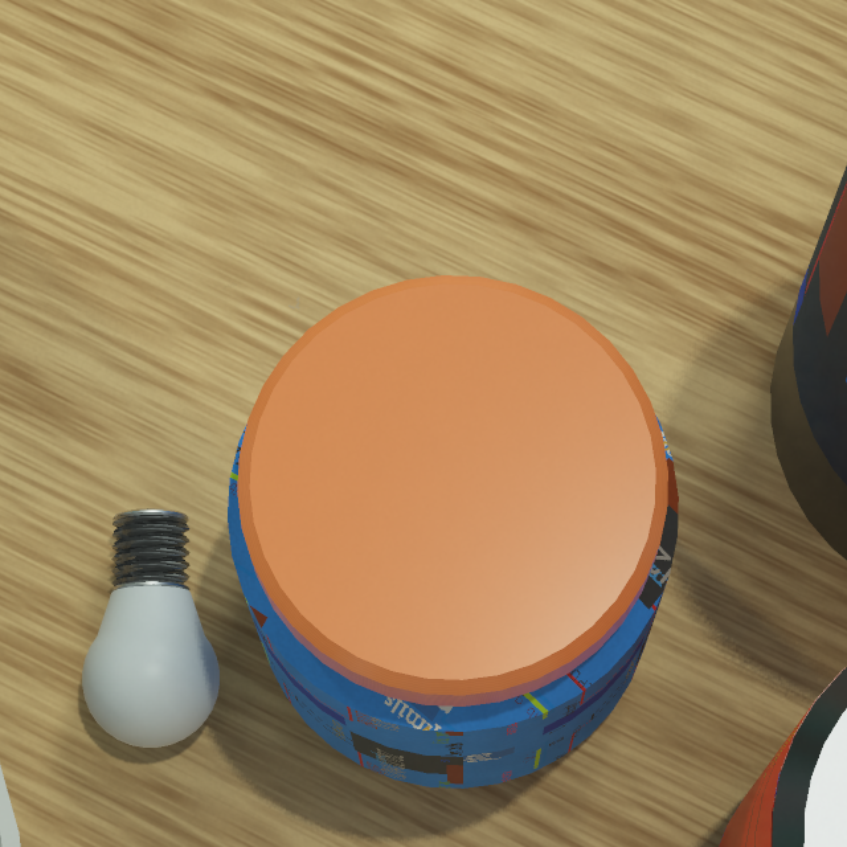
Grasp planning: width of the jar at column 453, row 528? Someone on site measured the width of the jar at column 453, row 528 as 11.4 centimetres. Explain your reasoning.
True size = 11.4 cm (from the question)
No estimate is needed, so the answer is 11.4 cm.
